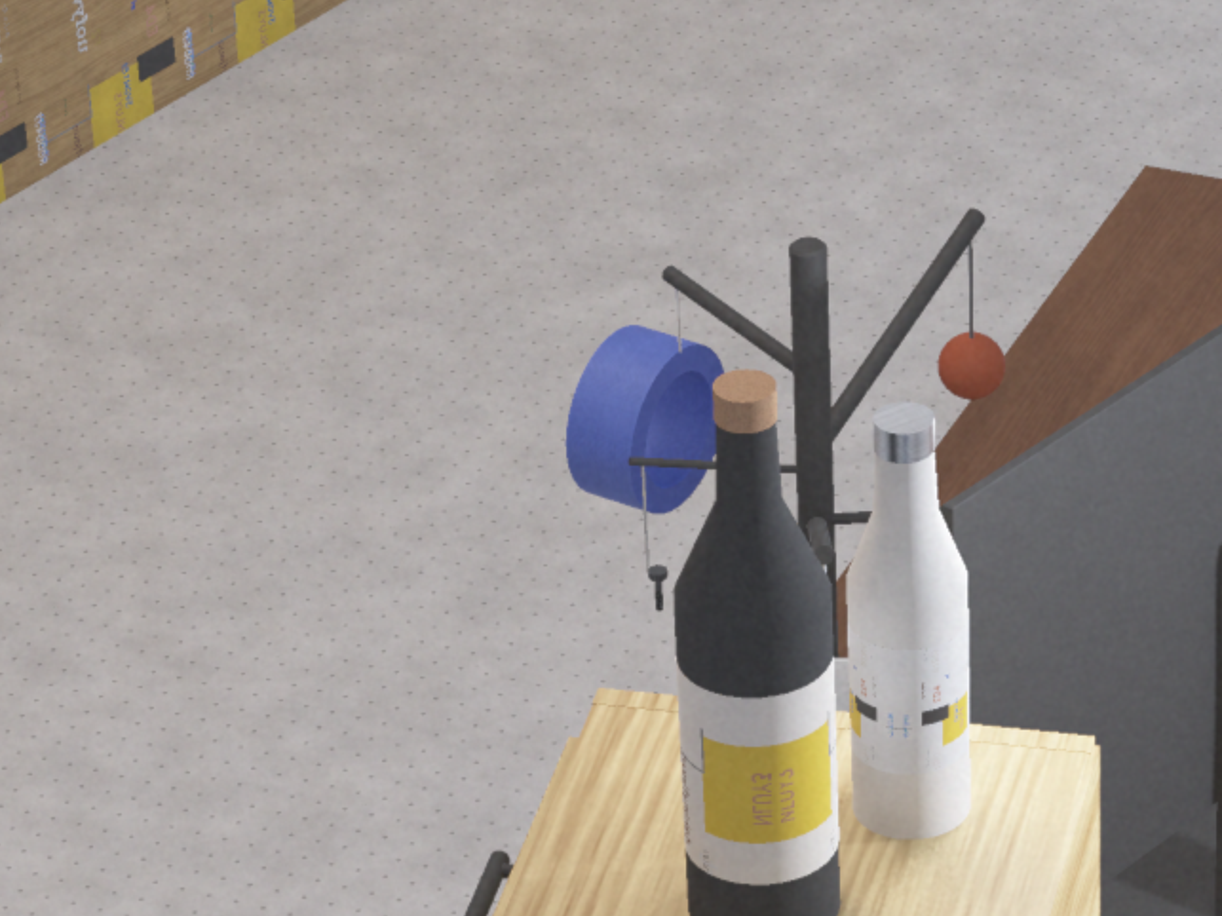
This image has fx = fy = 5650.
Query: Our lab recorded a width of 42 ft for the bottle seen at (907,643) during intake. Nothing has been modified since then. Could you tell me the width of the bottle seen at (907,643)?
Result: 42 ft can't be right. It looks like about 0.2 ft.
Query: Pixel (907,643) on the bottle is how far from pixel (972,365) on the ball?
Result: approximately 2.6 ft
